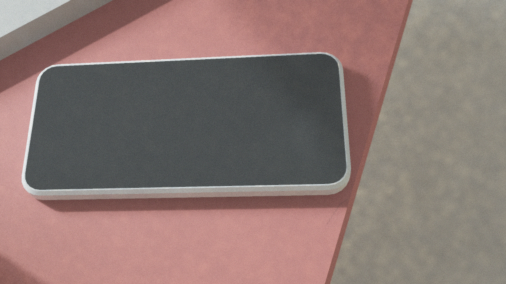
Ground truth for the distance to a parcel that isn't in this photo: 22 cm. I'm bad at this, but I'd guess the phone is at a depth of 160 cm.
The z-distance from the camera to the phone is 28 cm.
